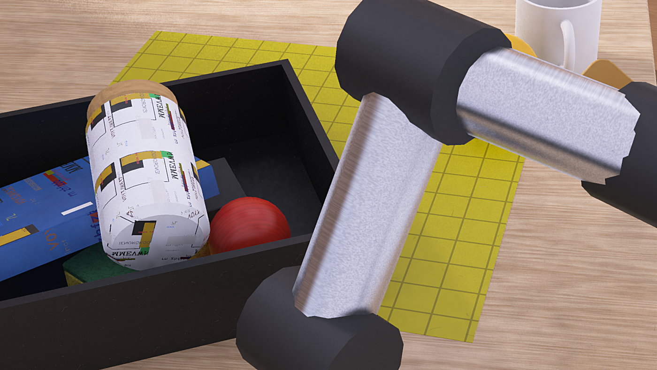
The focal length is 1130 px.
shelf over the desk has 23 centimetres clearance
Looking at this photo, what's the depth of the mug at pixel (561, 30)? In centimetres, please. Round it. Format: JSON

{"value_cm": 106}

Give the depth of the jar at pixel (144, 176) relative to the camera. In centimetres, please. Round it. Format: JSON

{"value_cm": 80}

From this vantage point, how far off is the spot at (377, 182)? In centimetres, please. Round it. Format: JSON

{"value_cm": 62}

